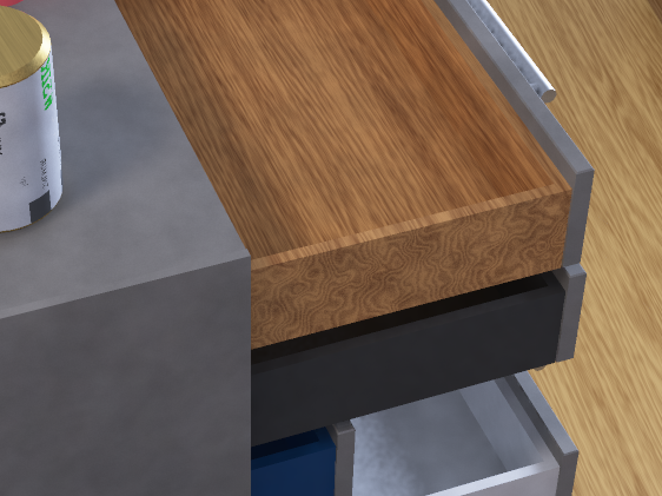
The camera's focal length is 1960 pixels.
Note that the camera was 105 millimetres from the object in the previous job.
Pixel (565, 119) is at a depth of 2930 millimetres.
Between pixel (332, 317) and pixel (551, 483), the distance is 278 millimetres.
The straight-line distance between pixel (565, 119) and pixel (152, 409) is 1869 millimetres.
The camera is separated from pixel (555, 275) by 1240 millimetres.
